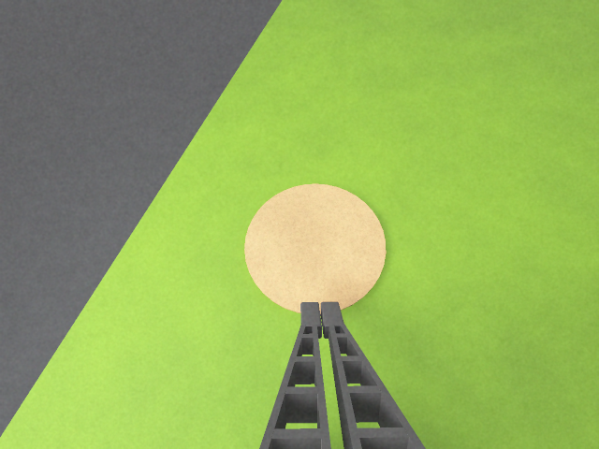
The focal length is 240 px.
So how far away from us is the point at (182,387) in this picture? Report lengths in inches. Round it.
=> 5
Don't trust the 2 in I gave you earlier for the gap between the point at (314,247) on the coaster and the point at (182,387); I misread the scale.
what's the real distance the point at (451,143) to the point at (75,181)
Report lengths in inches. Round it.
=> 60
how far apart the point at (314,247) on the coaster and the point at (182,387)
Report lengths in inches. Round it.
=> 5
